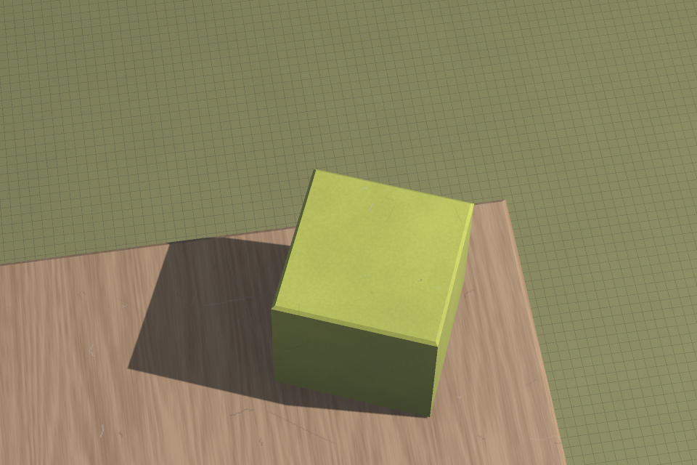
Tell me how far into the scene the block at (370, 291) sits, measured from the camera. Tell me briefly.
Roughly 60.9 cm from the viewpoint.

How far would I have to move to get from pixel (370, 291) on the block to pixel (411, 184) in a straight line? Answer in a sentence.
The distance is about 105.1 cm.

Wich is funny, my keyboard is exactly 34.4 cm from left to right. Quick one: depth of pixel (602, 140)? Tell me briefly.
Around 168.2 cm.

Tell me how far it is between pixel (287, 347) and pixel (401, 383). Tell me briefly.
Around 3.8 cm.

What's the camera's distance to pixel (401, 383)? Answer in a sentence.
The depth is 62.8 cm.

